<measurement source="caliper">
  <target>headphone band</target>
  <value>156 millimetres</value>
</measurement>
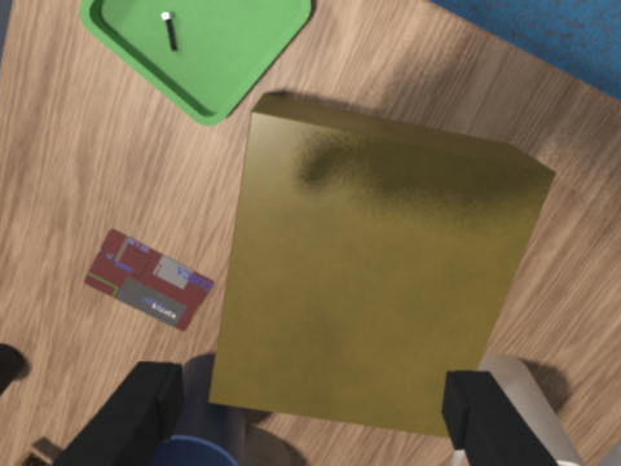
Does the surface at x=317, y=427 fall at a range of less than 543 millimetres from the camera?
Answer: yes
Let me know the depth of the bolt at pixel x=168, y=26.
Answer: Depth: 306 millimetres.
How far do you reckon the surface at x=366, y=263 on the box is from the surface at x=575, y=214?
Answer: I'd say 173 millimetres.
